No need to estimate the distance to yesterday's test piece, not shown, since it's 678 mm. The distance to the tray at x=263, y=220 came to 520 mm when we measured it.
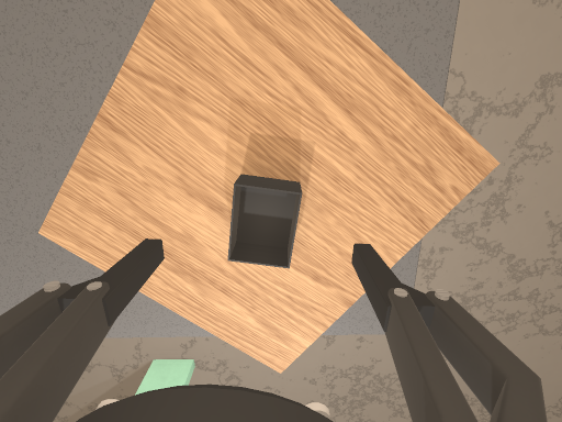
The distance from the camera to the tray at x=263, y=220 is 520 mm.
